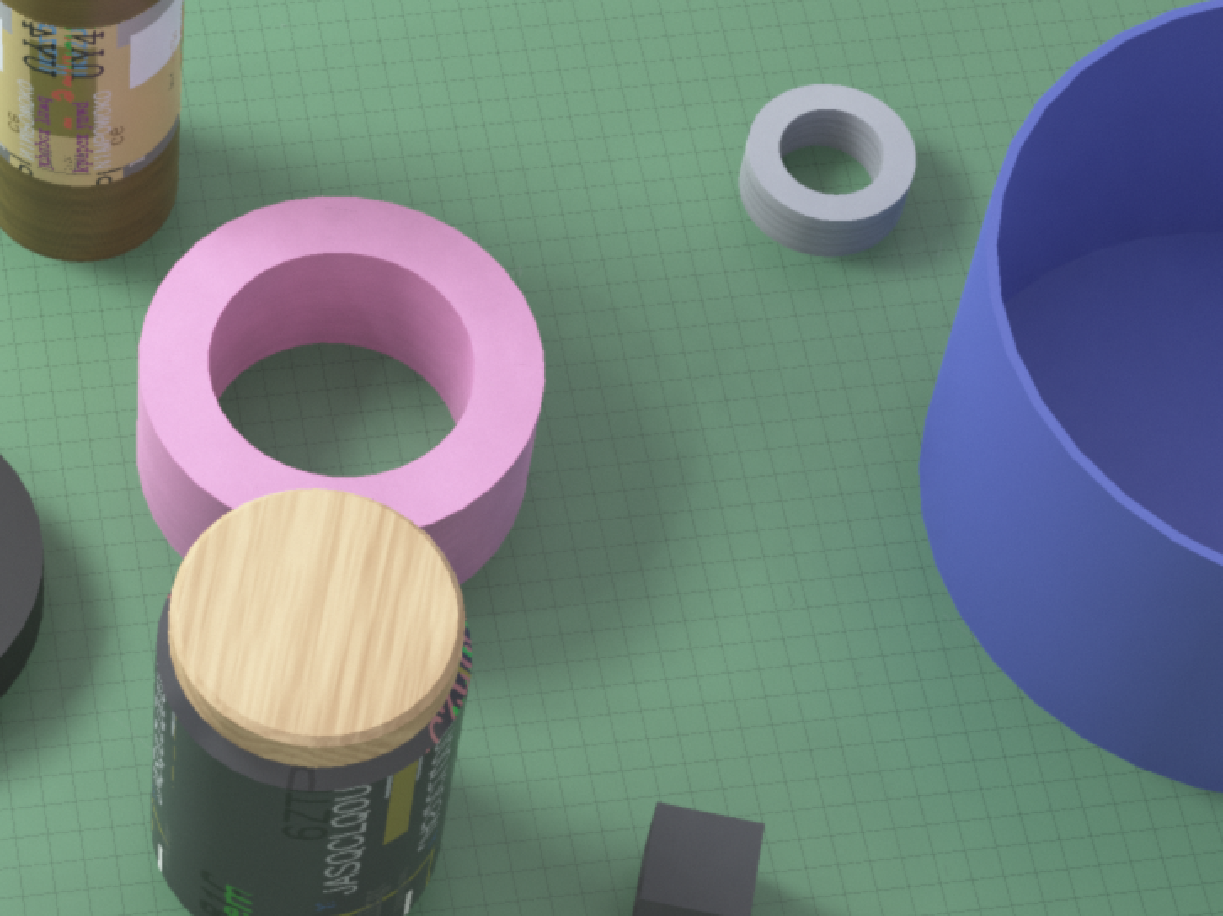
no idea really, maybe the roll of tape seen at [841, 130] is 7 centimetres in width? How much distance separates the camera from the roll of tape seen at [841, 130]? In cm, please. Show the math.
Actual size ≈ 5.0 cm
Edges: (745, 150), (906, 190)
Size in the image = √((906 − 745)² + (190 − 150)²) = 166 px
Focal length ≈ 3920 px
Distance from the camera = focal length × actual size ÷ size in the image = 3920 × 5.0 ÷ 166 = 118.1 cm
